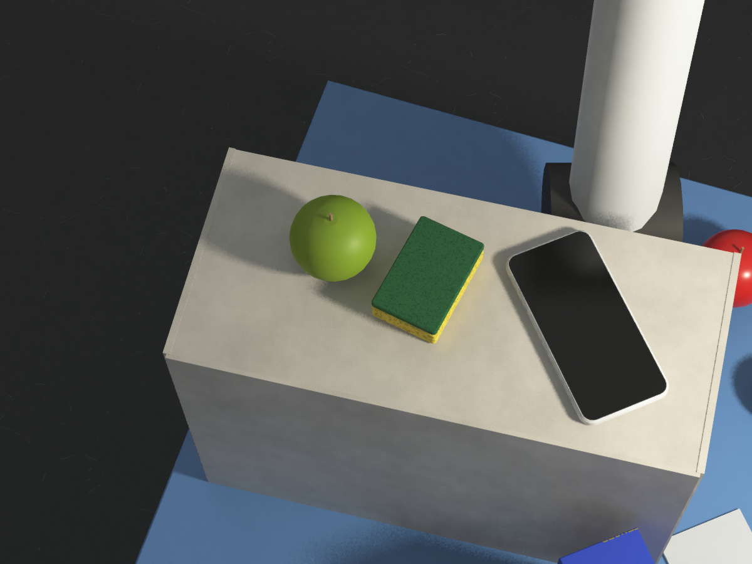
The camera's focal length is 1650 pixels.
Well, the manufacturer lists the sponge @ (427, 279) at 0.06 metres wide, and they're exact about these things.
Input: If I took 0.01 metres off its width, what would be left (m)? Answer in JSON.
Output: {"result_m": 0.05}
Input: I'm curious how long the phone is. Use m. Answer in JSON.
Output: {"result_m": 0.16}
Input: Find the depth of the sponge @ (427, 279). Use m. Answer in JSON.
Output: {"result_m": 1.3}
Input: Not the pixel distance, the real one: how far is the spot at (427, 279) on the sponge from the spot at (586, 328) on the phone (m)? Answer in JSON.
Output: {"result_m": 0.13}
